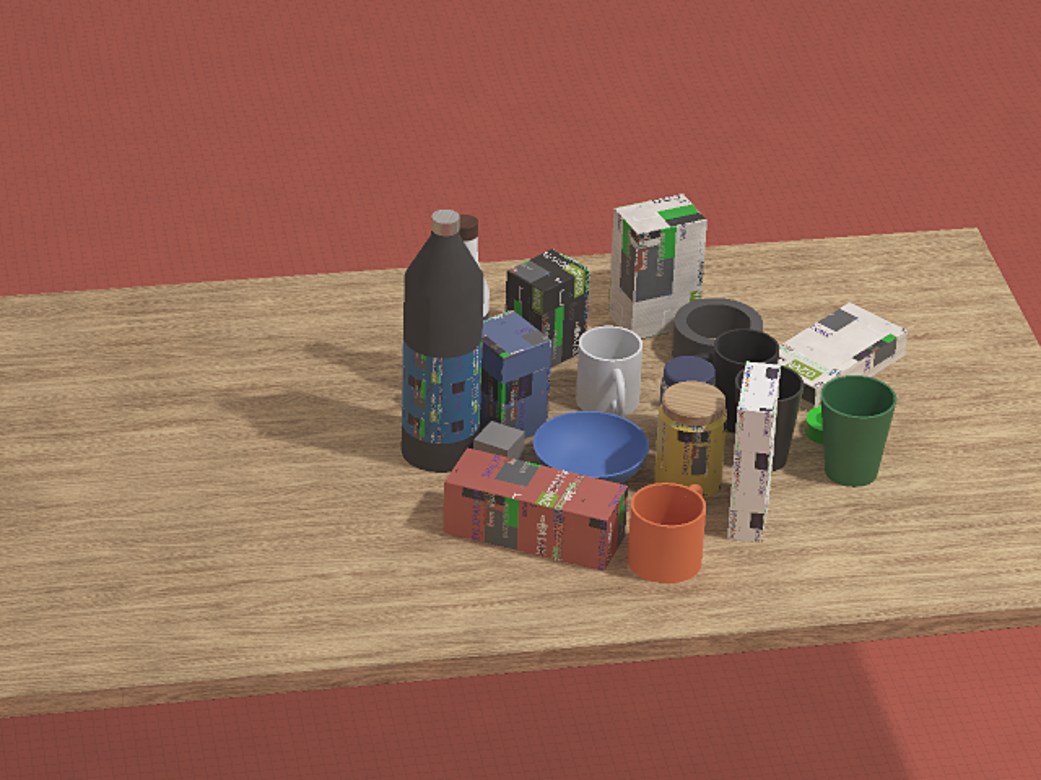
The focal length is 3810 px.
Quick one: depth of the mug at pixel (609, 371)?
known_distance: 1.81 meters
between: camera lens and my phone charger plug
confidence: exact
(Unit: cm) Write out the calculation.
True span ≈ 10.2 cm
Edge pixels: (607, 411), (611, 327)
Span in pixels = √((611 - 607)² + (411 - 327)²) = 84 px
Depth = focal length · true span / span in pixels = 3810 · 10.2 / 84 = 462.6 cm
